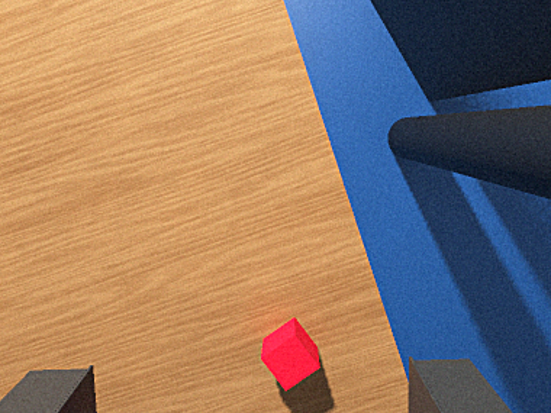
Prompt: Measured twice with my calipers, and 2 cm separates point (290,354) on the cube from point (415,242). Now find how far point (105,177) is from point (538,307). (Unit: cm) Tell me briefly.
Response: Around 107.8 cm, point to point.

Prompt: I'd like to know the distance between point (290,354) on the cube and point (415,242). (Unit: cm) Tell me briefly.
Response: 2 cm can't be right. It looks like about 85.4 cm.

